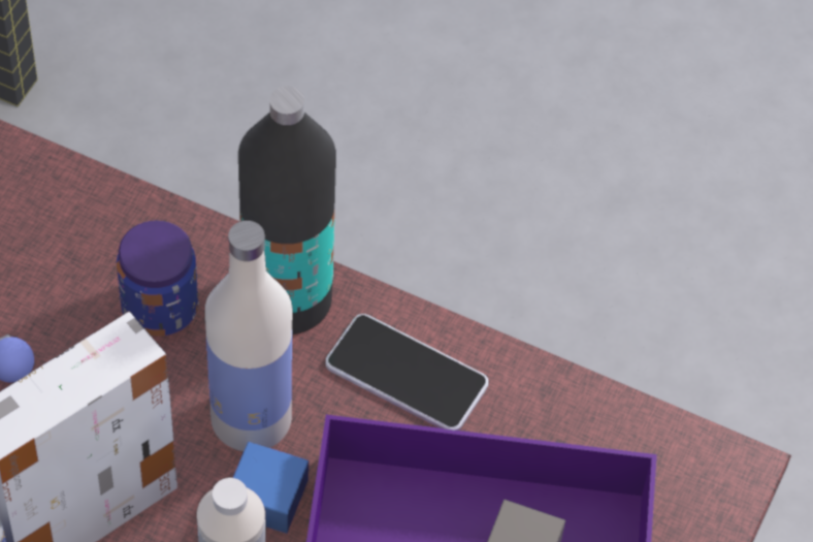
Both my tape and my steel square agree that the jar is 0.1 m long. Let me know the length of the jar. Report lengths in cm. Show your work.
True size = 10.0 cm (as stated)
No estimate is needed, so the answer is 10.0 cm.
